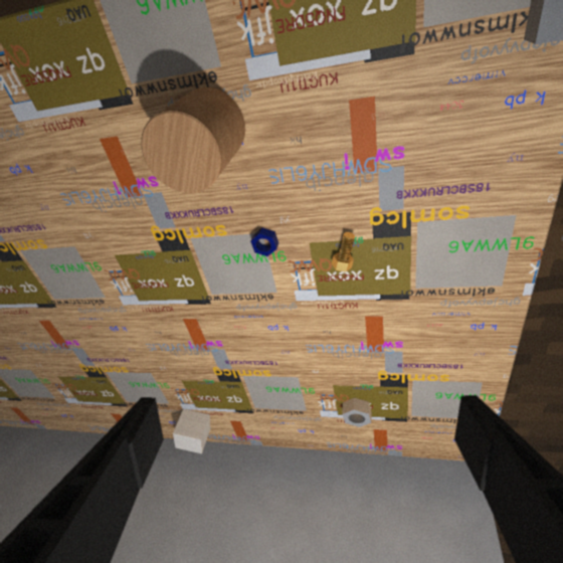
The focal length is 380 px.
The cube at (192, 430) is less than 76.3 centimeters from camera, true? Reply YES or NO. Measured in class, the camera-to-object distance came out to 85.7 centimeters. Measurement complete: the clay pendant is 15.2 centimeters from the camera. NO
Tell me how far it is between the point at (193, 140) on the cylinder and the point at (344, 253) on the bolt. 25.1 centimeters
